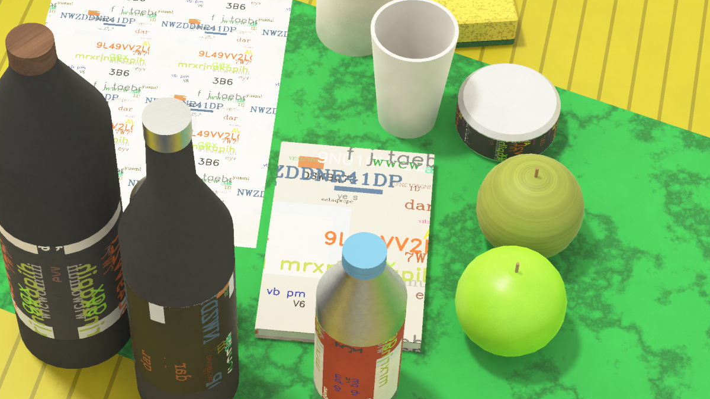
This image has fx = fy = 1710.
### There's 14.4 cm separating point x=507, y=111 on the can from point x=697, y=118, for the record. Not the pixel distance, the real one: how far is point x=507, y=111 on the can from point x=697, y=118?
14.4 cm.

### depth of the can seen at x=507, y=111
116.6 cm.

